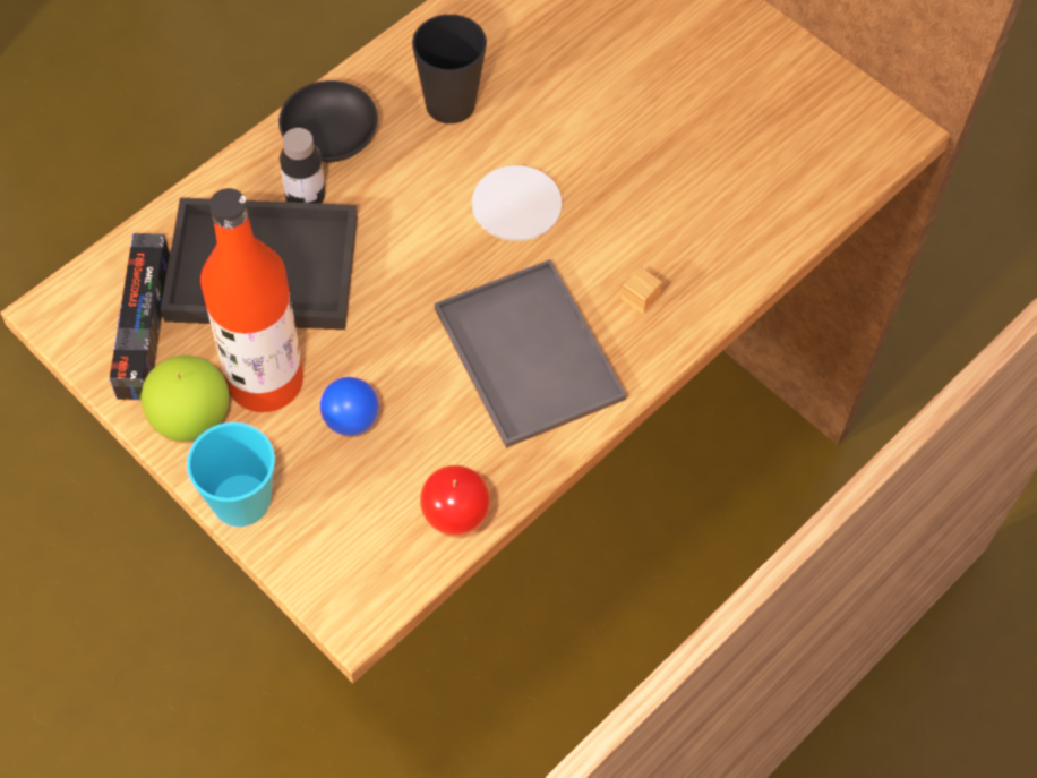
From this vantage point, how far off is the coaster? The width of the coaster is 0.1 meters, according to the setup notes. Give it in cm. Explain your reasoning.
Actual span = 10.0 cm (given)
Edge pixels: (472, 203), (560, 203)
Span in pixels = 560 - 472 = 88 px
Focal length ~ 1730 px
Distance from the camera = focal length * actual span / span in pixels = 1730 * 10.0 / 88 = 196.6 cm
